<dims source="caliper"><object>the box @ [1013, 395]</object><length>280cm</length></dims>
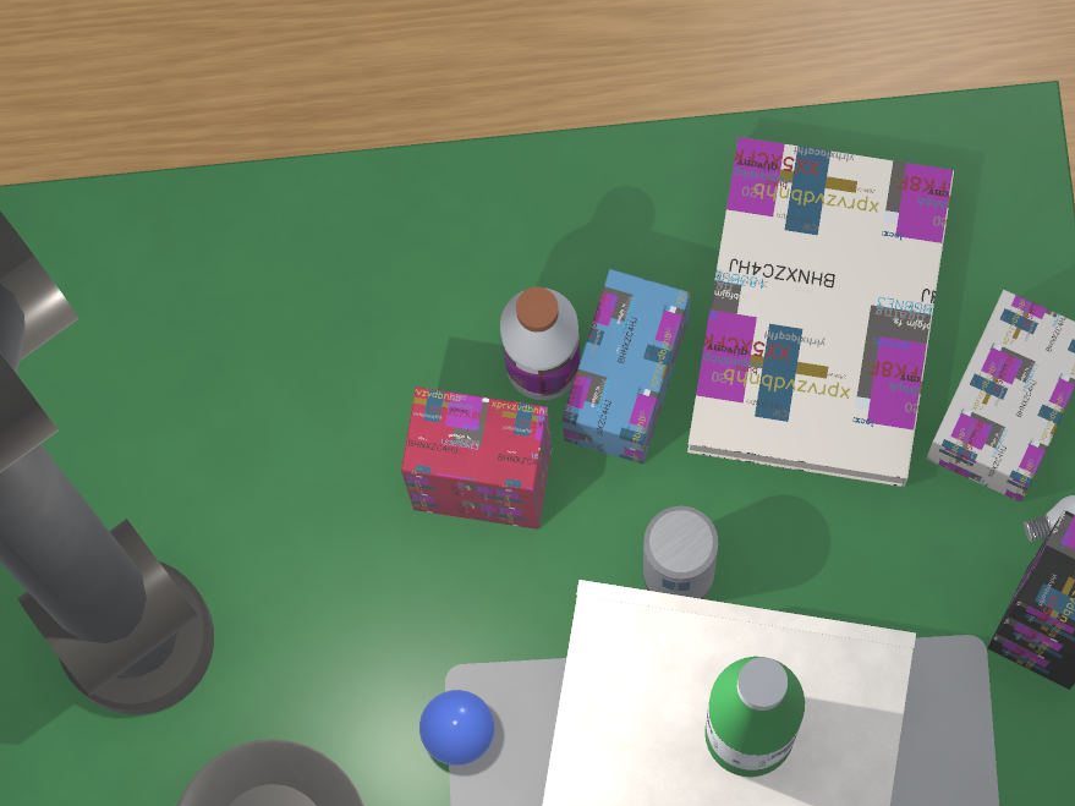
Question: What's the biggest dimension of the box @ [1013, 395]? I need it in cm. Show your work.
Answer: 280cm can't be right, so I'll go by the picture.
Depth ~ 251.7 cm
Opposite edges: (974, 479), (1051, 310)
Apparent size = sqrt((1051 - 974)**2 + (479 - 310)**2) = 186 px
Focal length ~ 3390 px
Physical size = depth * apparent size / focal length = 251.7 * 186 / 3390 = 13.8 cm
